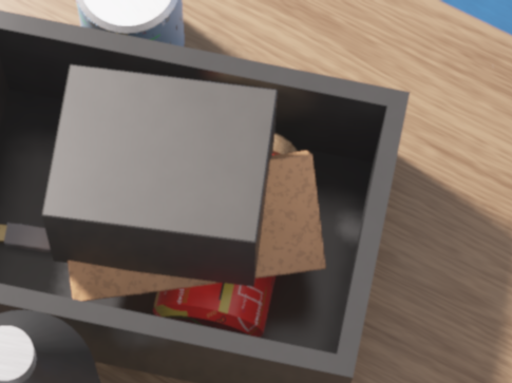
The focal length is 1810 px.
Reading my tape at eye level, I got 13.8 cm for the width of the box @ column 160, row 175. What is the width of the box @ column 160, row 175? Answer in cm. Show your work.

Actual size ~ 13.8 cm, as given
Answer: 13.8 cm
